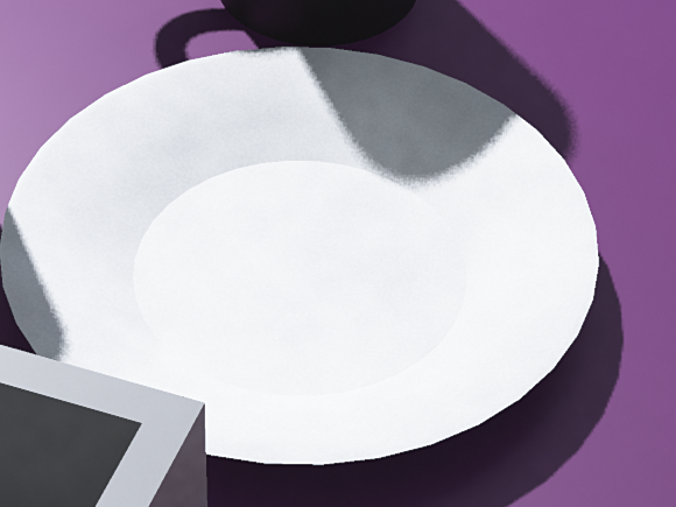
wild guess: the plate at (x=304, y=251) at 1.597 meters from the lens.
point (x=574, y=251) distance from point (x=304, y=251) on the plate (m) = 0.082
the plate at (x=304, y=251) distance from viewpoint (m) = 0.77
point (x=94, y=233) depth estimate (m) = 0.765
